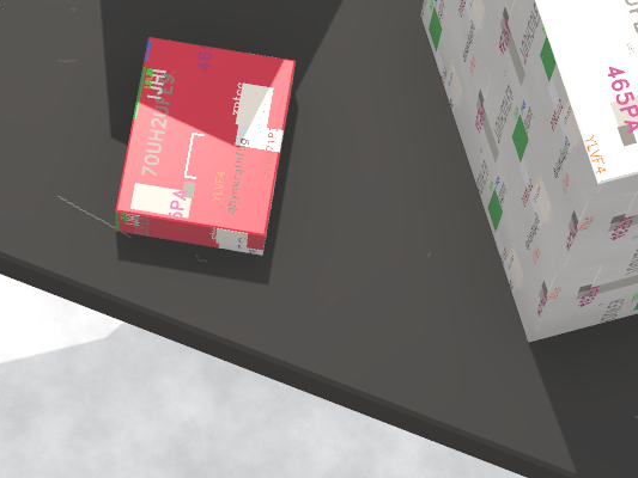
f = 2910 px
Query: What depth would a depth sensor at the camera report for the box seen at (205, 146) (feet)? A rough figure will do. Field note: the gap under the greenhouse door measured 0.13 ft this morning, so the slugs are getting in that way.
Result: 4 ft
